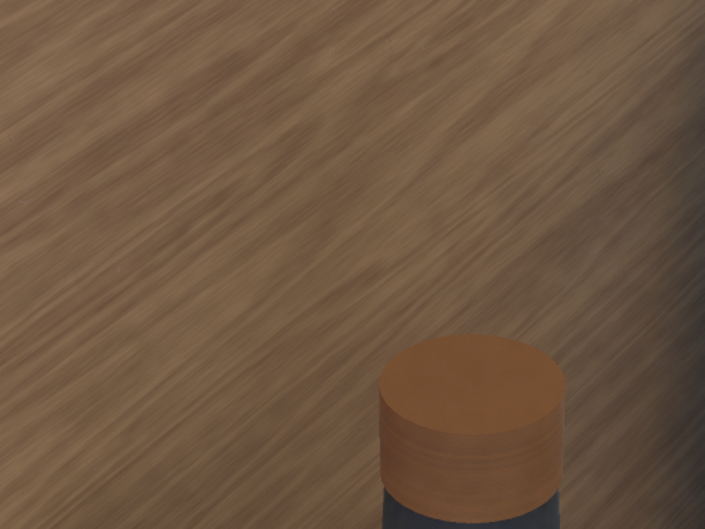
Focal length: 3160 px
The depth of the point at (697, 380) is 0.799 m.
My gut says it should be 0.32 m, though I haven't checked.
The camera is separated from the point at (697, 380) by 0.799 m.
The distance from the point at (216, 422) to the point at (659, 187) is 0.185 m.
